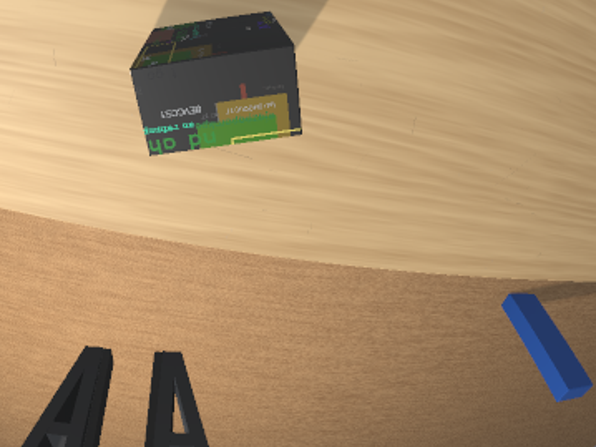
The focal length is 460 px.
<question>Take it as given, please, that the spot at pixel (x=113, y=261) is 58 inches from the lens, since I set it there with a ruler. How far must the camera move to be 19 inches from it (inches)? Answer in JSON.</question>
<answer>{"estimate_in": 39}</answer>
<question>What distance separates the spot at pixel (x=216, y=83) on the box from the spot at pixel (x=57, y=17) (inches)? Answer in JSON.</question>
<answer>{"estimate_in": 5.8}</answer>
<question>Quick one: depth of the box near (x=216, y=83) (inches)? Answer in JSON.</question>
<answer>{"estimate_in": 8.3}</answer>
